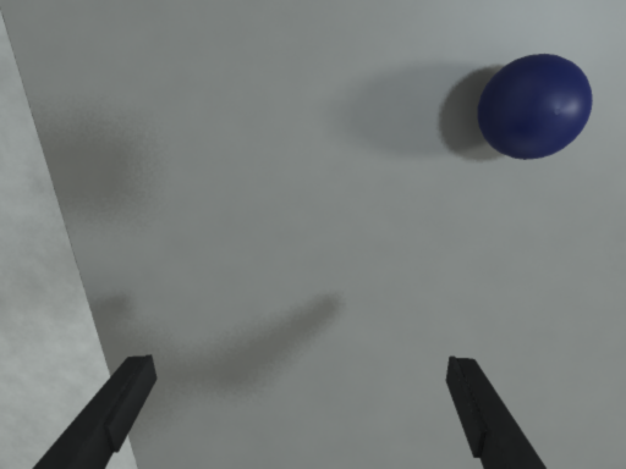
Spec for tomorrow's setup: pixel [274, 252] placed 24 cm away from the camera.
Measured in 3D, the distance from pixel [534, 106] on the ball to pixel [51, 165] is 21.3 cm.
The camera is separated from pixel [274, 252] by 21 cm.
